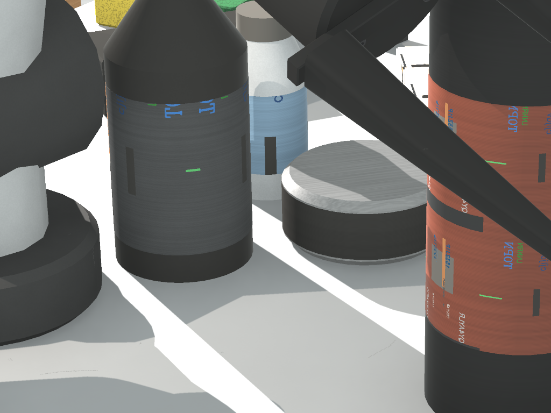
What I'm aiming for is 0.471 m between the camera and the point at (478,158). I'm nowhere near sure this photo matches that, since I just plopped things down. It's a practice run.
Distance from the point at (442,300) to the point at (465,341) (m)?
0.02 m
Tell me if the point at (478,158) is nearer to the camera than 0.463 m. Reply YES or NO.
NO
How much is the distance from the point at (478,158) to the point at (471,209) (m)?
0.13 m
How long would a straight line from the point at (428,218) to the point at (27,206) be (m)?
0.202 m
